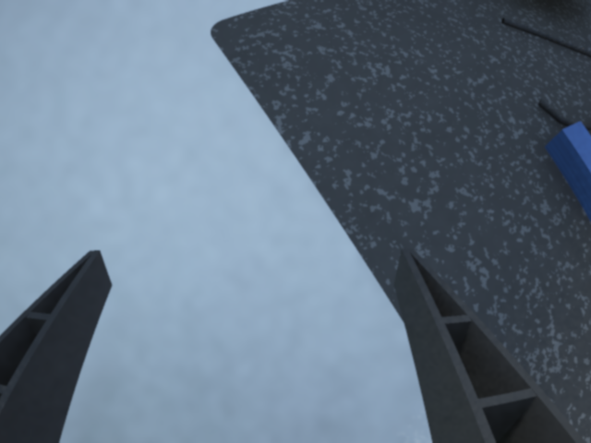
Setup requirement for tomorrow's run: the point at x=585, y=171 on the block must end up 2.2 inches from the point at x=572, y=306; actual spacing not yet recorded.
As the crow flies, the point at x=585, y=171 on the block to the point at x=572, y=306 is 2.8 inches.
